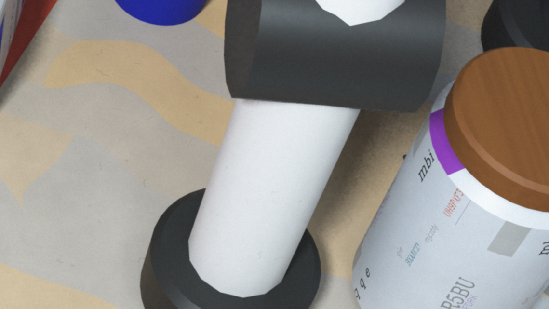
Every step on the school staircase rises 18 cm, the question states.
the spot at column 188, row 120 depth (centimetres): 63.8
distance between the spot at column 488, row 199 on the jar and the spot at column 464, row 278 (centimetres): 4.6
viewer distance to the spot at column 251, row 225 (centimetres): 50.3
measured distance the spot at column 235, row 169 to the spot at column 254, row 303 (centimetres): 7.8
